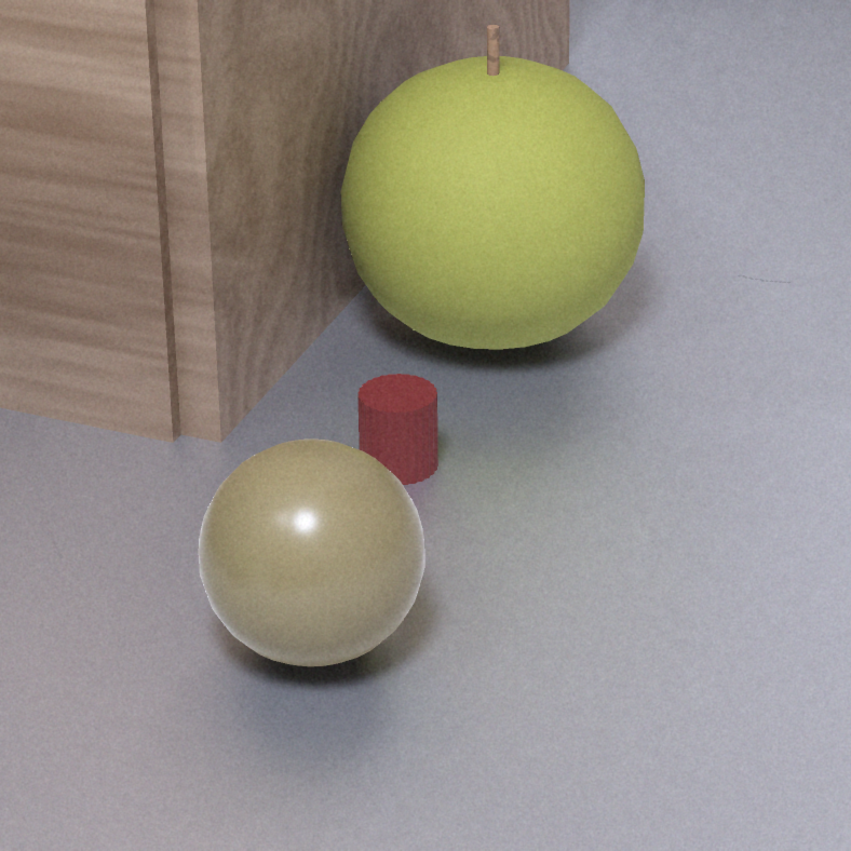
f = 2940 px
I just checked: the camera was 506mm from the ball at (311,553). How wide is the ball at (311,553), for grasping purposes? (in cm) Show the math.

Depth ~ 50.6 cm (your figure)
Endpoints: (199, 552), (423, 552)
Size in the image = 423 - 199 = 224 px
Actual size = depth * size in the image / focal length = 50.6 * 224 / 2940 = 3.9 cm
